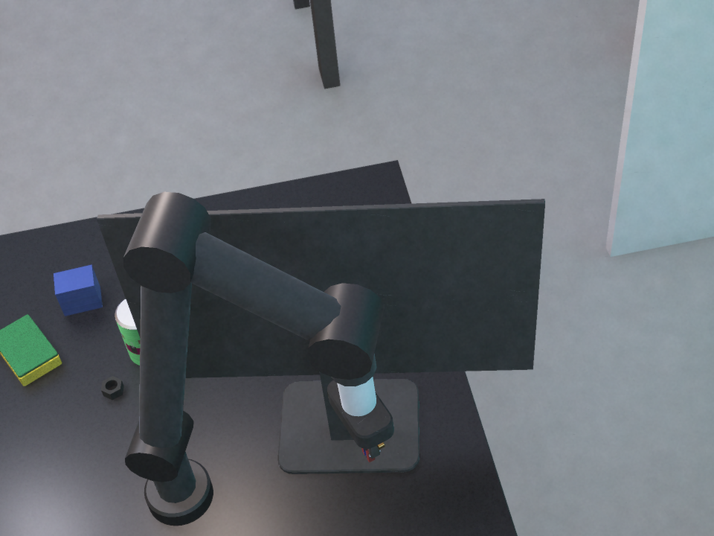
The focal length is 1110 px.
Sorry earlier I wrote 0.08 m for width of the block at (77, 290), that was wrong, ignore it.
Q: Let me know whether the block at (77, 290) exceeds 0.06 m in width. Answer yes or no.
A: yes
